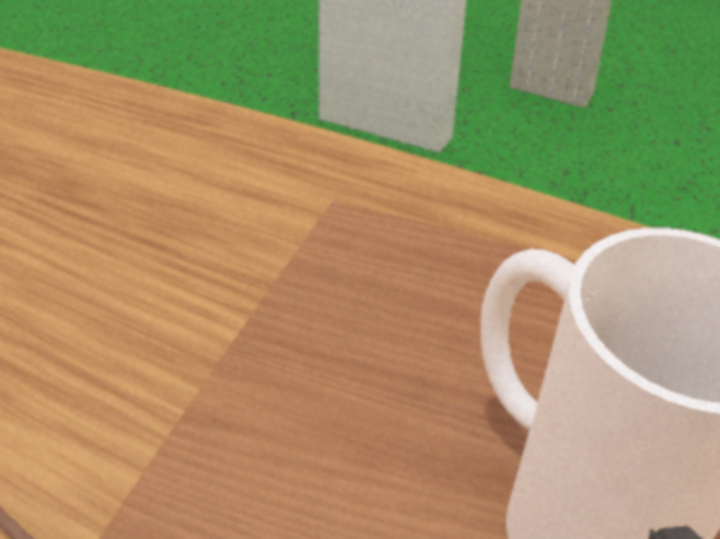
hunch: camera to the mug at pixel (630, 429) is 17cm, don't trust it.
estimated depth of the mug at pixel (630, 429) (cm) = 18.9
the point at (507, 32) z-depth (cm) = 240.4
